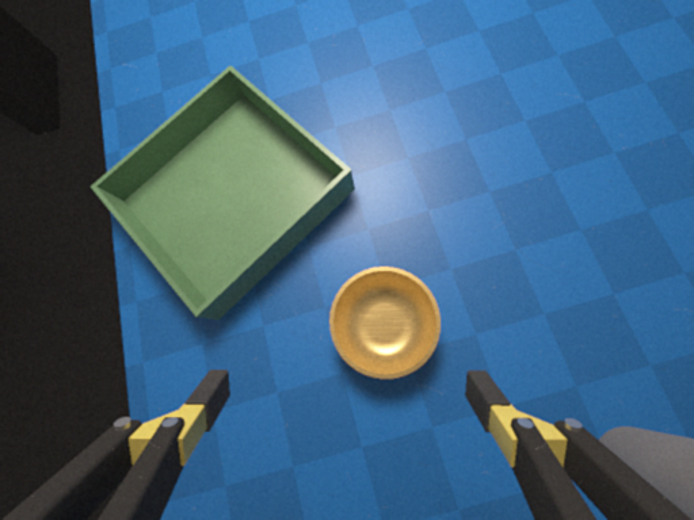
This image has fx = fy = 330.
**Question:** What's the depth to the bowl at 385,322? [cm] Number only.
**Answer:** 26.6

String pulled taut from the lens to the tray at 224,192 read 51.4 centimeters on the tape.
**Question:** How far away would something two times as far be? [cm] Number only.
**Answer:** 102.8

